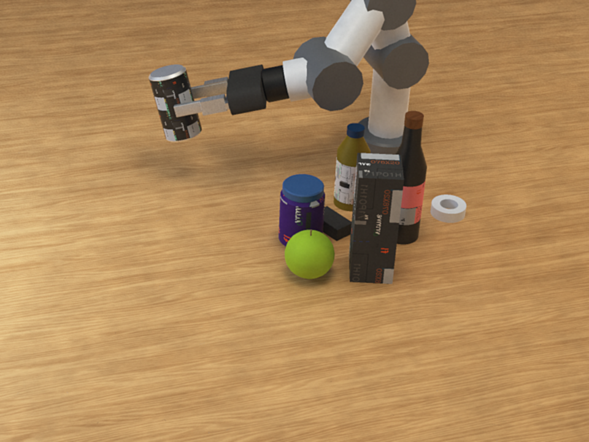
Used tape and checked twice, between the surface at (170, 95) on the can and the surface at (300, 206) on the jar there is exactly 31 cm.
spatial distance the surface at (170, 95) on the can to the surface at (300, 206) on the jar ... 31 cm.
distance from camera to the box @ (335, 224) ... 192 cm.
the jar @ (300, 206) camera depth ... 184 cm.
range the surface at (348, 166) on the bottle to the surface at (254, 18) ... 82 cm.
